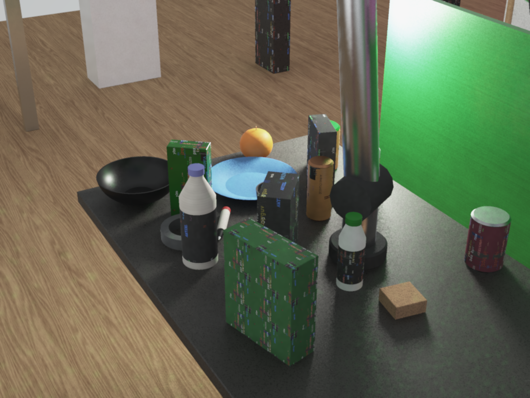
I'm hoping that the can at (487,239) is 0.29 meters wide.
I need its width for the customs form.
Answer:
0.07 meters wide.
